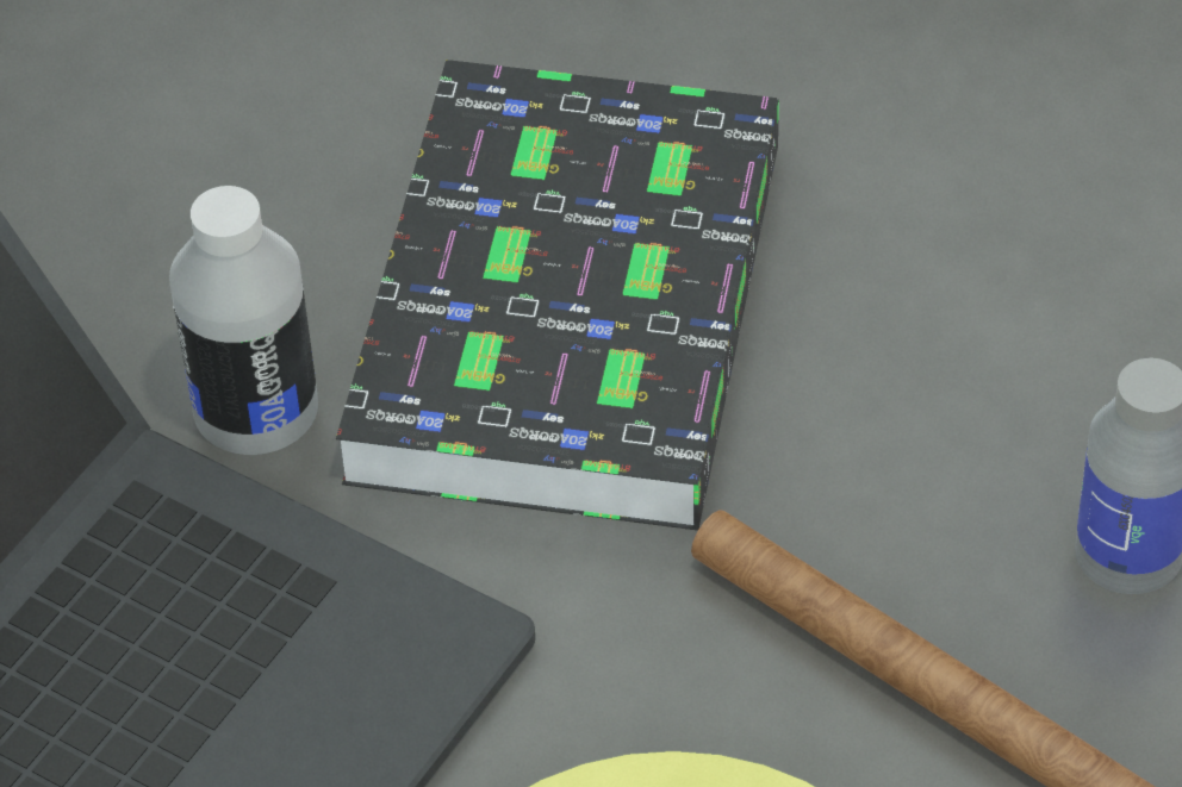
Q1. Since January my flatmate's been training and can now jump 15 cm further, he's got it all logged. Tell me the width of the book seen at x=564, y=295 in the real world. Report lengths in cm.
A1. 17

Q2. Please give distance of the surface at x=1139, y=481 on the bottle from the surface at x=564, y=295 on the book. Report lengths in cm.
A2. 29

